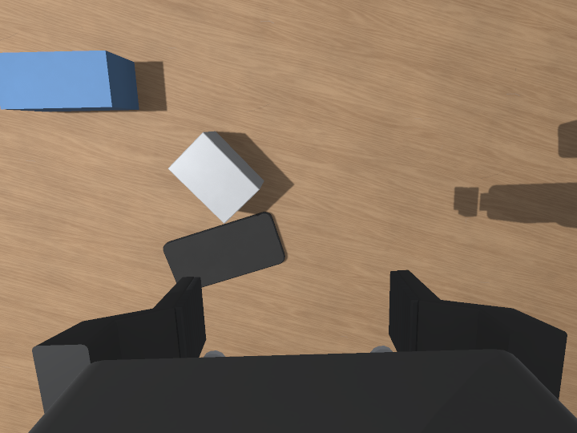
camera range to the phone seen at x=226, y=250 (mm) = 498
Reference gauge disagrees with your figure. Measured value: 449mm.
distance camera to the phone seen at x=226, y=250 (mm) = 449
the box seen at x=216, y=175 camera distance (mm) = 374
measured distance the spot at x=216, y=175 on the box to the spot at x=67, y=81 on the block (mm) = 157
